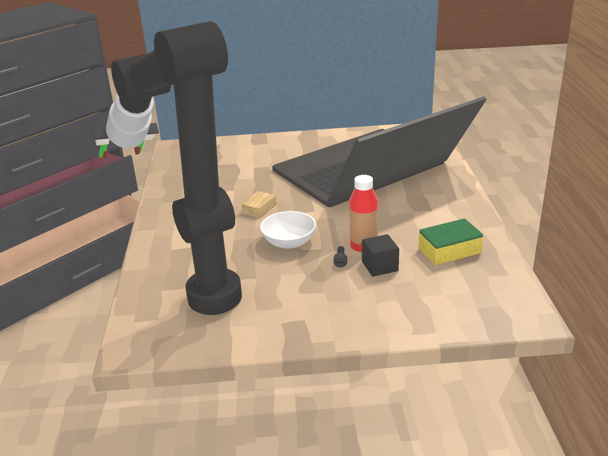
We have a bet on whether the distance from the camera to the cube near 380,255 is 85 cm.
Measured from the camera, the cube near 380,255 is 110 cm away.
